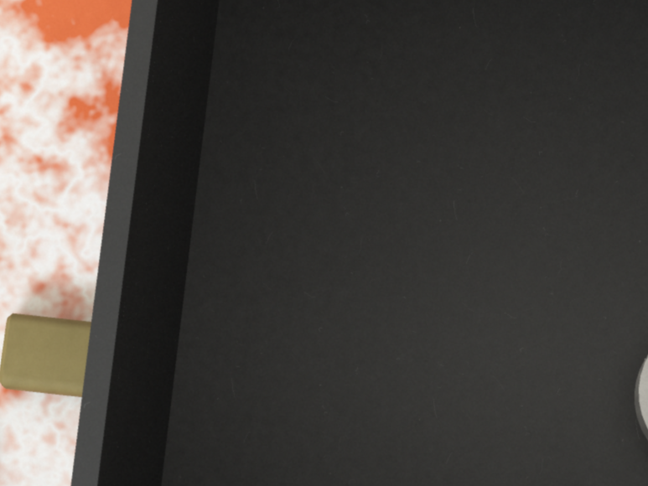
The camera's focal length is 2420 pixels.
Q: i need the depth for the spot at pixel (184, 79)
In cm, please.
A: 98.7 cm.
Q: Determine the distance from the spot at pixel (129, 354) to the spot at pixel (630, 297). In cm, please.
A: 27 cm.
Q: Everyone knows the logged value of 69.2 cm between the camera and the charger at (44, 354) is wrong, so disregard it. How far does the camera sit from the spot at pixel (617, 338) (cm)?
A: 106.7 cm.
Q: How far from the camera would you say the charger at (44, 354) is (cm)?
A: 105.6 cm.
